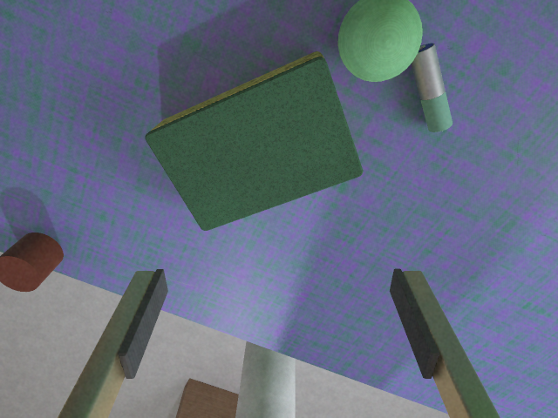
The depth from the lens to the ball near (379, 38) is 17 cm.
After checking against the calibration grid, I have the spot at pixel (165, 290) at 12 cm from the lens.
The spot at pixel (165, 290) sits 12 cm from the camera.
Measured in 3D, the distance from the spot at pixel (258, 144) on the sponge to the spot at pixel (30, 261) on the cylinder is 20.9 cm.
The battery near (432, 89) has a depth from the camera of 22.2 cm.
